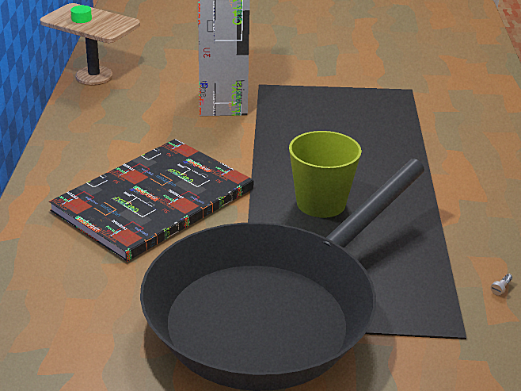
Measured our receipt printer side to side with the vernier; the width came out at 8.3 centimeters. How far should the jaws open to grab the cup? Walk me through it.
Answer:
Depth ≈ 111.3 cm
Edge pixels: (293, 174), (354, 174)
Apparent size = 354 - 293 = 61 px
Focal length ≈ 930 px
Real size = depth * apparent size / focal length = 111.3 * 61 / 930 = 7.3 cm
